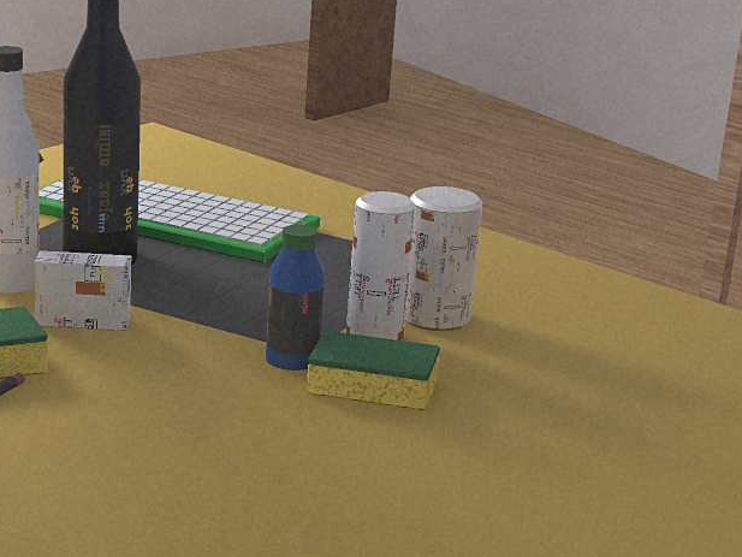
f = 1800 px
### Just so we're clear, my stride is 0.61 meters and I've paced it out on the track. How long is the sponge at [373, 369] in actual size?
around 0.11 meters

